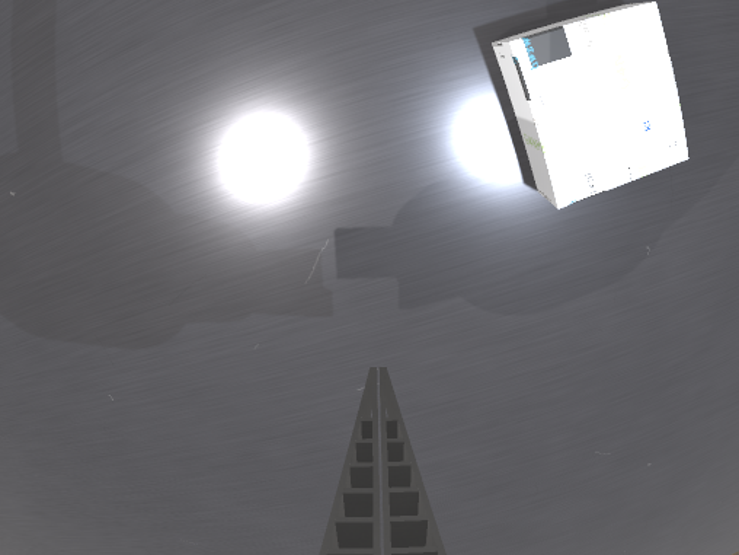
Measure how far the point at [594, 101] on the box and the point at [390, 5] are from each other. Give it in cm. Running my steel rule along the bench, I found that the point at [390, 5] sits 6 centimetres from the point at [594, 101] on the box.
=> 6
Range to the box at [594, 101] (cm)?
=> 11.2
